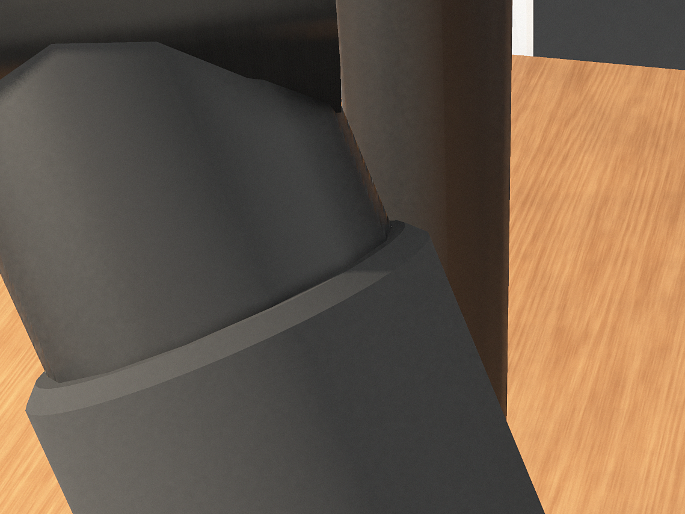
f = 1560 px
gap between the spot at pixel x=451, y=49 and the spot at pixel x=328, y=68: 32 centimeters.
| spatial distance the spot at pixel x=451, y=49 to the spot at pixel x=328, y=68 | 32 centimeters. |
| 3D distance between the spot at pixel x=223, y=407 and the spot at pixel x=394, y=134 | 35.9 centimeters. |
